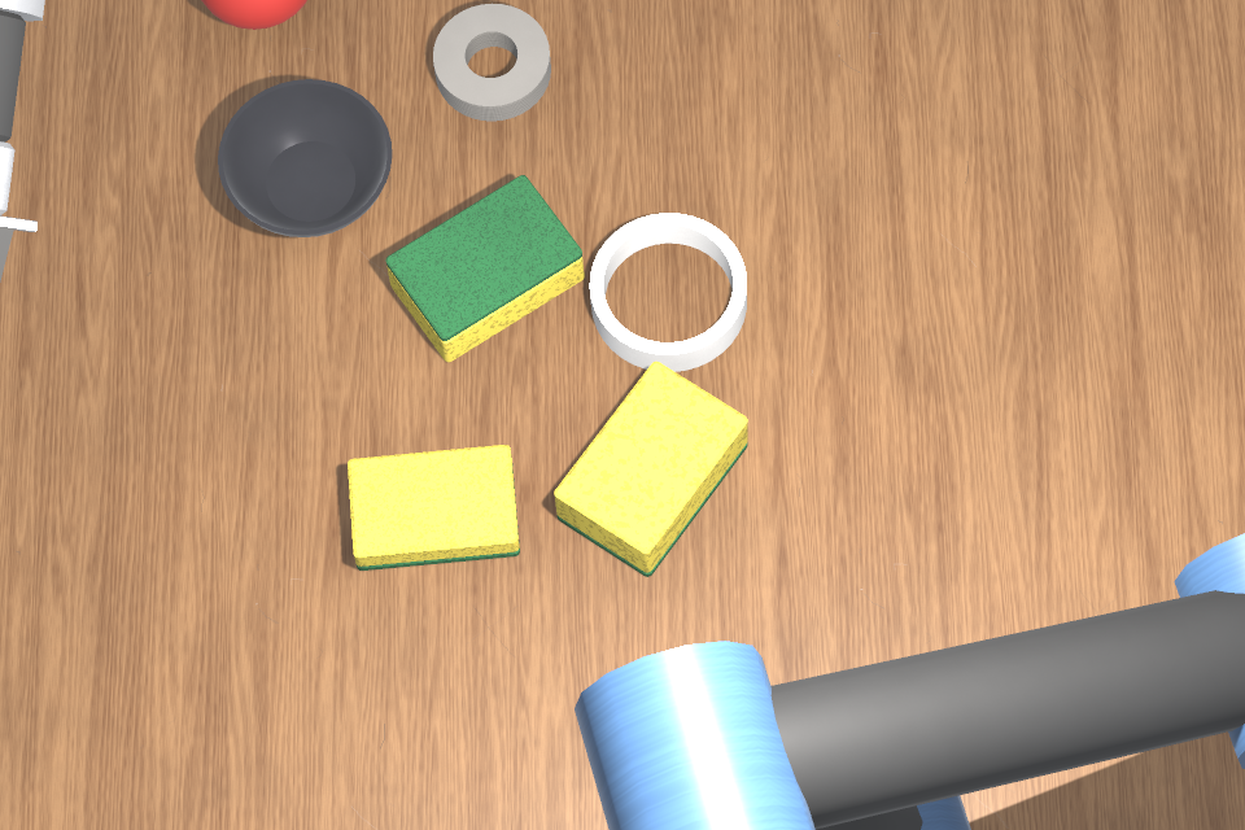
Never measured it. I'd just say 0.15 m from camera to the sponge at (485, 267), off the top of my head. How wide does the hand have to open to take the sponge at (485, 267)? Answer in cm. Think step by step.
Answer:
Distance ≈ 227.2 cm
Edges: (454, 216), (518, 320)
Span in the image = √((518 - 454)² + (320 - 216)²) = 122 px
Focal length ≈ 3870 px
True span = distance · span in the image / focal length = 227.2 · 122 / 3870 = 7.2 cm
